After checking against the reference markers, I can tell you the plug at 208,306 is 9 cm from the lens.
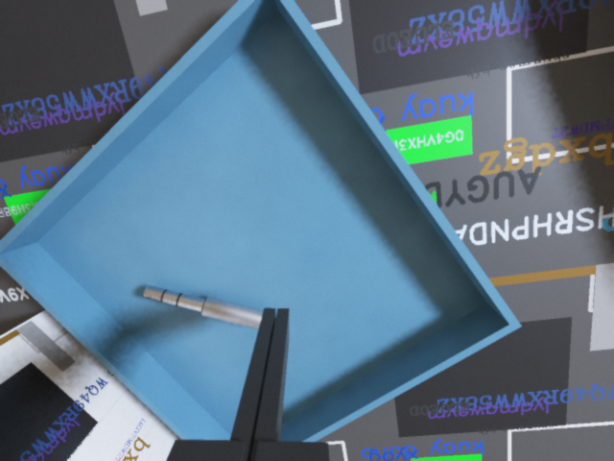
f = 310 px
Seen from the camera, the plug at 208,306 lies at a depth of 9 cm.
